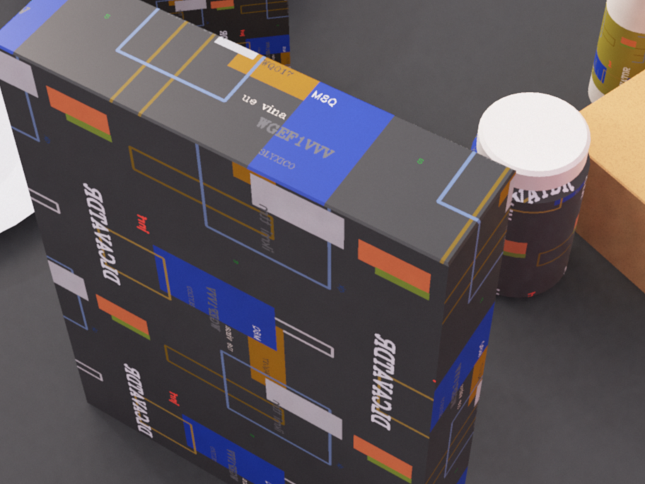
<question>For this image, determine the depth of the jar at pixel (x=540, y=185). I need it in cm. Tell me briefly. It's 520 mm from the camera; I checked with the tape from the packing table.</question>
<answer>You said it's 52 cm.</answer>
